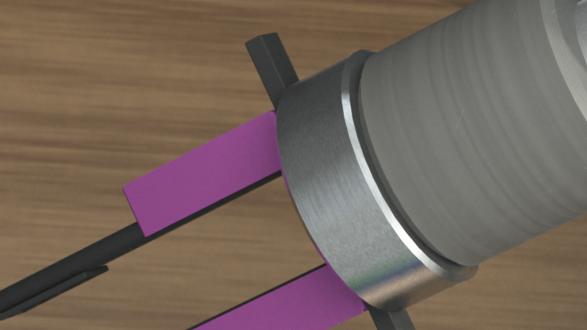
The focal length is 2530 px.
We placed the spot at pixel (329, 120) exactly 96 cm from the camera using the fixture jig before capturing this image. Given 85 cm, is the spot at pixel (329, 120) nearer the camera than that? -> No
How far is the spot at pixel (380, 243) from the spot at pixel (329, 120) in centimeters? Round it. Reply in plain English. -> Straight line: 5 cm.
